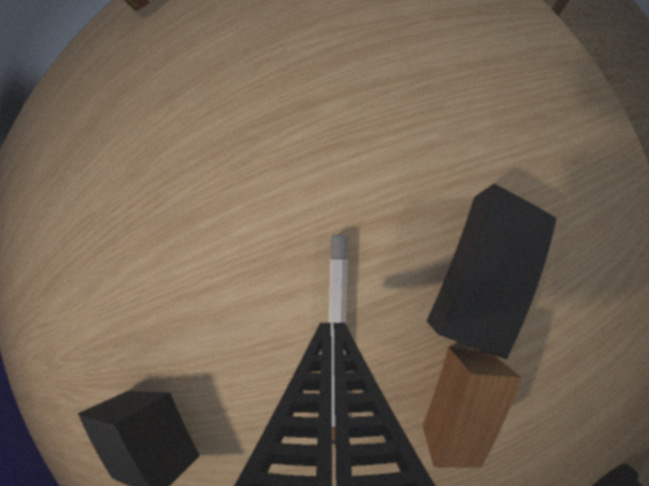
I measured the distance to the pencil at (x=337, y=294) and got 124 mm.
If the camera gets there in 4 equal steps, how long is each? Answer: 31 mm
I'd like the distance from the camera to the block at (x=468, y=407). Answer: 83 mm
